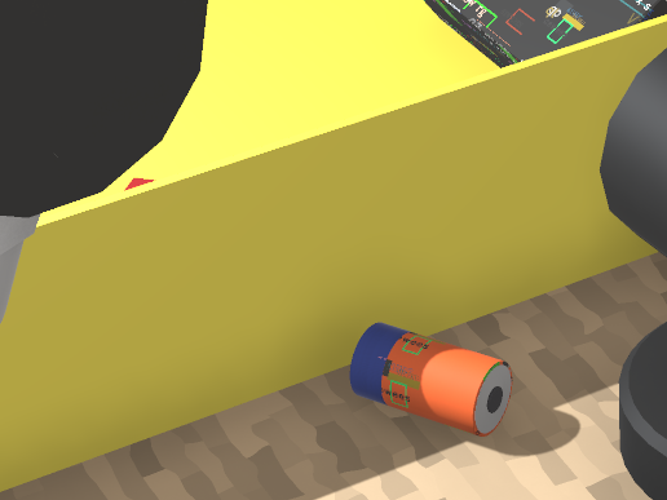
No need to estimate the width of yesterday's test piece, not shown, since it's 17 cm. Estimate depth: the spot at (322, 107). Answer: 122.8 cm
